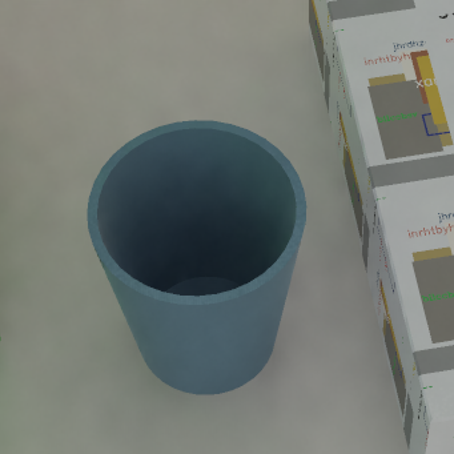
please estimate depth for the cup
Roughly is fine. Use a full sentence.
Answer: In camera coordinates, the cup has a depth of 0.61 metres.
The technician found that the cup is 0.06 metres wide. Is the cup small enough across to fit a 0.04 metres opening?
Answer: no
